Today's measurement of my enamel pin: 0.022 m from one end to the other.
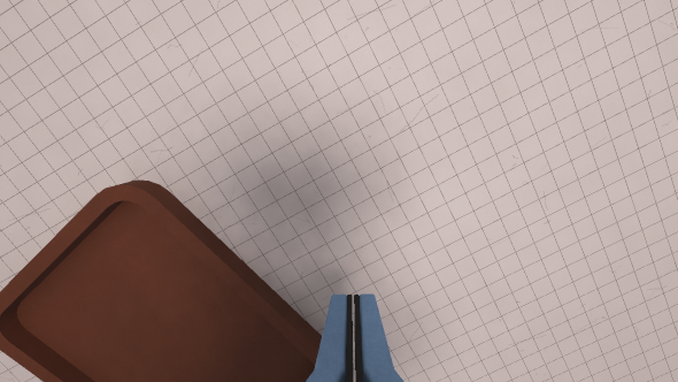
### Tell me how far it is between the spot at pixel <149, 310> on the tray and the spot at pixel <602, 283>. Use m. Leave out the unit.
0.198

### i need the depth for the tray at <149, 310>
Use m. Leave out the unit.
0.131

